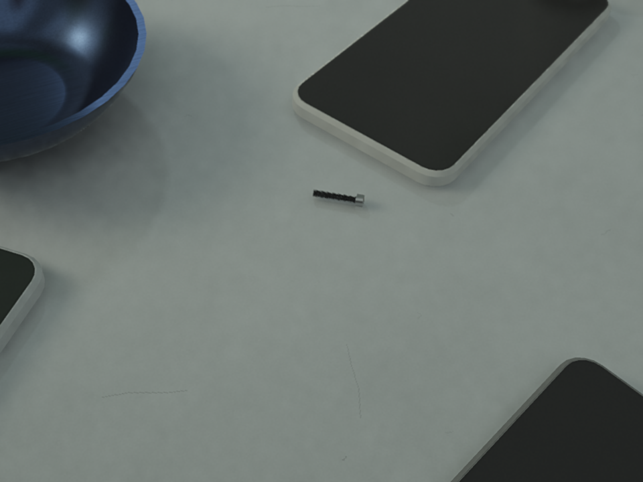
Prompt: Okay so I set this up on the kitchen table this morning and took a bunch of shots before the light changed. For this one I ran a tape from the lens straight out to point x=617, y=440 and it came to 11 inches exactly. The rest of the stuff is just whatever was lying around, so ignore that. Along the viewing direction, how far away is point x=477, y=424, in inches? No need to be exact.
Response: 11 inches

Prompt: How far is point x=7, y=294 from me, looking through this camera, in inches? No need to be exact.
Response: 12 inches

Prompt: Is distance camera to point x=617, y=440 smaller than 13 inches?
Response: Yes

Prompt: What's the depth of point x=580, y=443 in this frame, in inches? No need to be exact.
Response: 11 inches

